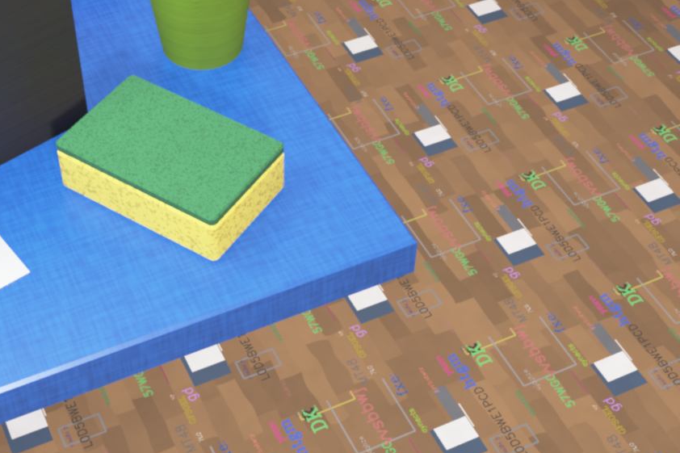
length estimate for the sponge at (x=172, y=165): 11.5 cm
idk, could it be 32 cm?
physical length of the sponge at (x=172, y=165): 11.5 cm
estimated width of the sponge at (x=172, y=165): 7.8 cm
